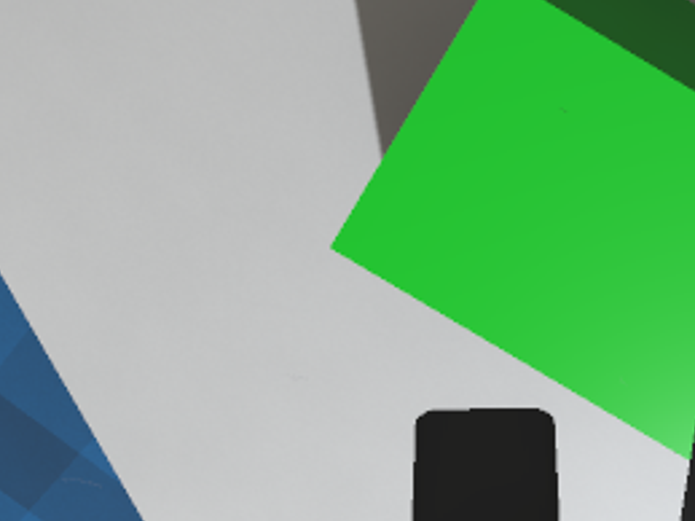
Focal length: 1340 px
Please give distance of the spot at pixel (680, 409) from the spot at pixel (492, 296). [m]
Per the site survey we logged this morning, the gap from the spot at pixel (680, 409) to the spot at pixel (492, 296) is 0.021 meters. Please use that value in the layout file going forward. 0.021 meters
